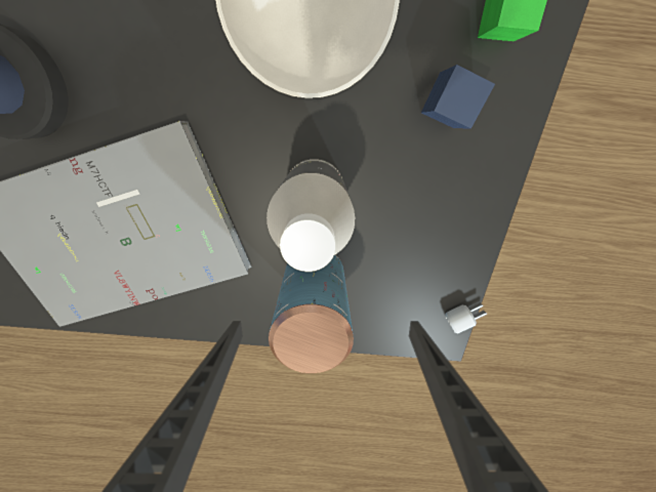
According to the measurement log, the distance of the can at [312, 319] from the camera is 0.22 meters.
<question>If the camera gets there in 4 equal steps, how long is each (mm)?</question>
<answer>55 mm.</answer>
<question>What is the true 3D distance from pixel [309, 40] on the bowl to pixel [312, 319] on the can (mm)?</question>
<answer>Approximately 232 mm.</answer>
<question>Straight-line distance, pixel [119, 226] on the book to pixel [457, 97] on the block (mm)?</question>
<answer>Approximately 336 mm.</answer>
